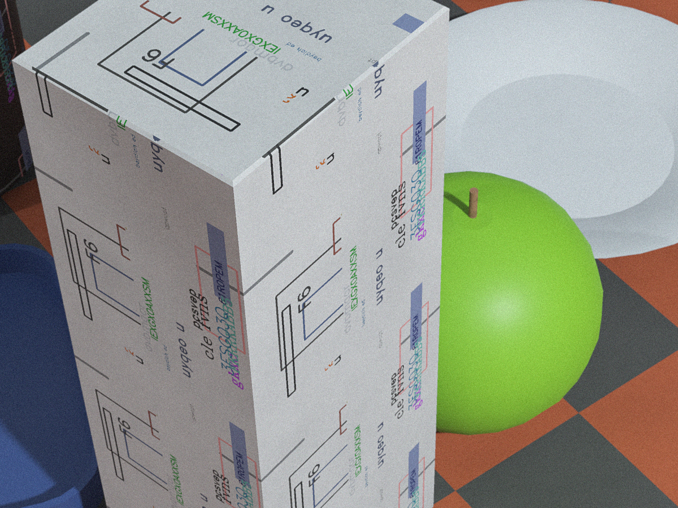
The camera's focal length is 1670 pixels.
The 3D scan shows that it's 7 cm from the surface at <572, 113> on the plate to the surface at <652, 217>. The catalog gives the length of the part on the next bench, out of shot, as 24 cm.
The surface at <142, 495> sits 48 cm from the camera.
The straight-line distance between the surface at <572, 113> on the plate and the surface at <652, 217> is 7 cm.
